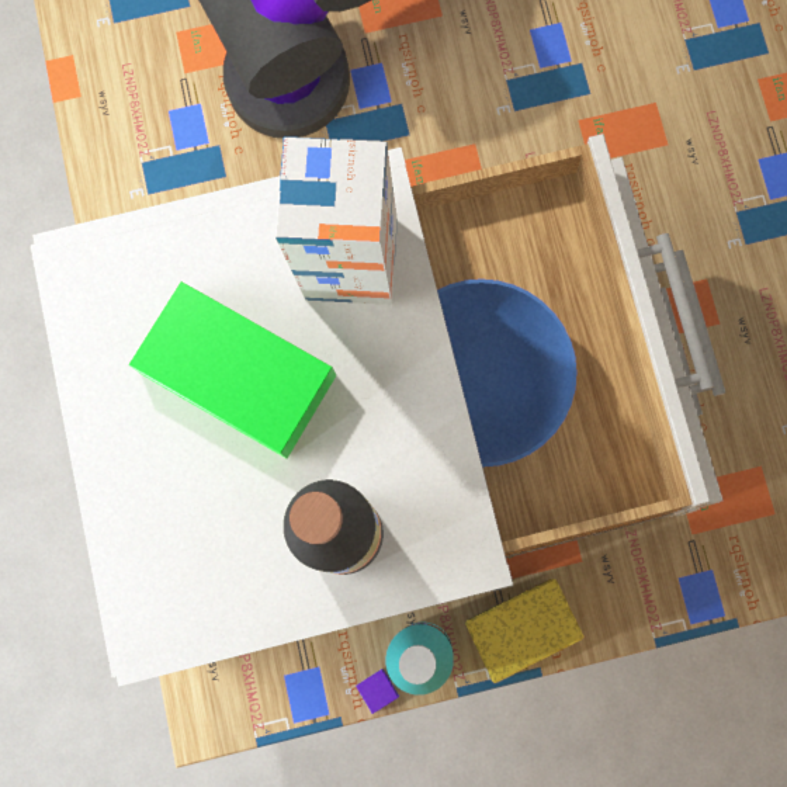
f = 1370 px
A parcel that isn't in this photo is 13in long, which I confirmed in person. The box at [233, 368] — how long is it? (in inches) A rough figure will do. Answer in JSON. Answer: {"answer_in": 5}
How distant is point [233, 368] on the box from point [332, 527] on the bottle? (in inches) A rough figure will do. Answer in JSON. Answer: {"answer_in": 10}
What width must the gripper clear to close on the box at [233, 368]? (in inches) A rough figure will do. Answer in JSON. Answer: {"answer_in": 3}
